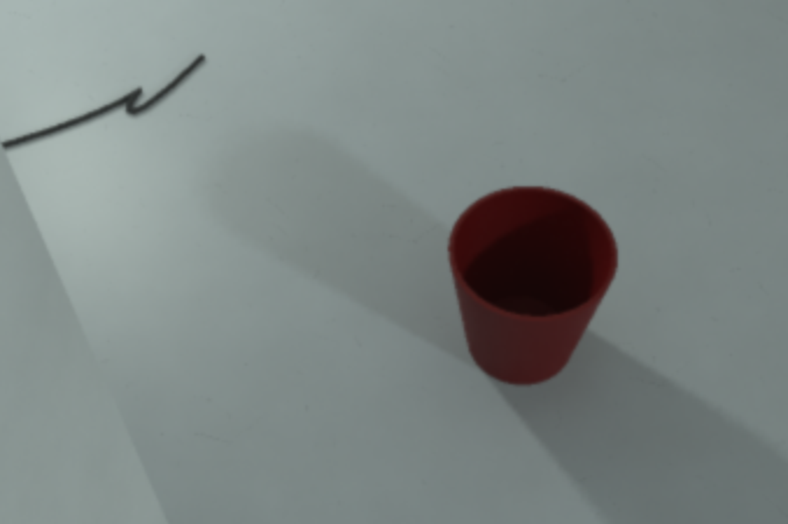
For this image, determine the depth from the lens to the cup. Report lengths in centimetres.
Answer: 68.7
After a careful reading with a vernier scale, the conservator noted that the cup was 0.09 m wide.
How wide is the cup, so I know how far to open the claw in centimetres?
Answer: 9
